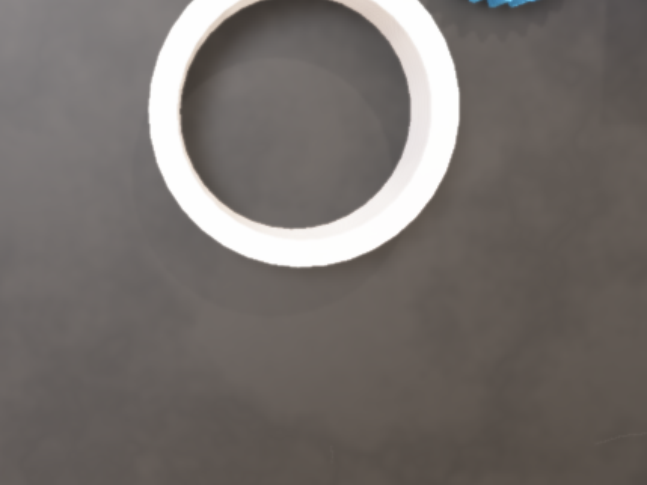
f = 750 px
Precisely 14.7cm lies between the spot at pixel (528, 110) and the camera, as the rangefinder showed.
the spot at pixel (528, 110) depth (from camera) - 14.7cm
